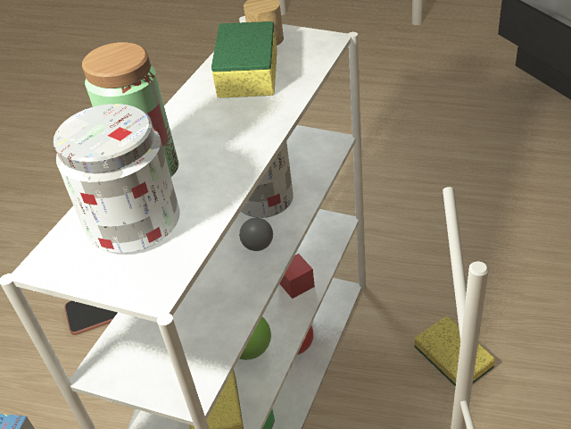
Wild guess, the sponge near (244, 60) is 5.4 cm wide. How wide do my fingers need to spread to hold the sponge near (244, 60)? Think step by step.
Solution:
Distance from the camera ≈ 79.3 cm
Edge pixels: (212, 61), (276, 58)
Size in pixels = √((276 − 212)² + (61 − 58)²) = 64 px
Focal length ≈ 710 px
Physical size = distance from the camera × size in pixels ÷ focal length = 79.3 × 64 ÷ 710 = 7.1 cm
